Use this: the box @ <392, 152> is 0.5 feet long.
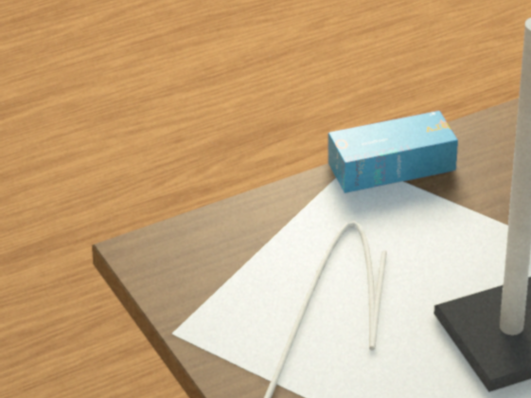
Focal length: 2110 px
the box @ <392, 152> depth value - 8 feet
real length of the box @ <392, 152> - 0.5 feet
